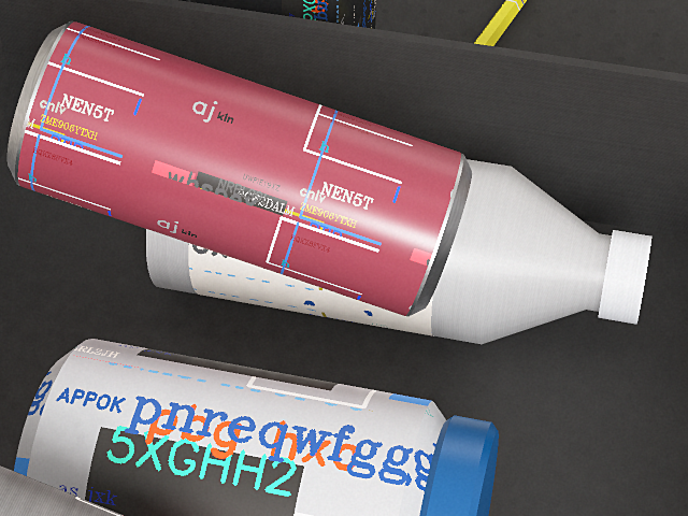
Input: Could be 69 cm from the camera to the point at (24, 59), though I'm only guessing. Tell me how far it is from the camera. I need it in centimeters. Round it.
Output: 62 cm
